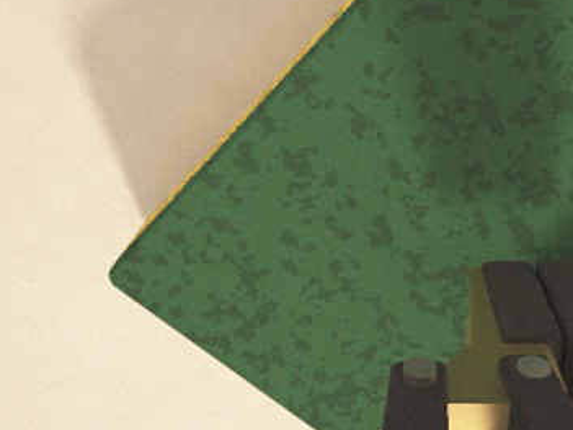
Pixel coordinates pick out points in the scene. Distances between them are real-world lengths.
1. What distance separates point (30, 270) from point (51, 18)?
6.4 cm.
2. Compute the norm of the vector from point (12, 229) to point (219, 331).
6.1 cm.
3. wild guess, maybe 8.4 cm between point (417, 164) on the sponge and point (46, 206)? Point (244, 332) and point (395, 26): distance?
7.2 cm.
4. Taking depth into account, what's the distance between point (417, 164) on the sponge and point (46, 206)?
9.2 cm.
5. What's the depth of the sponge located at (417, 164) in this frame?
12.1 cm.
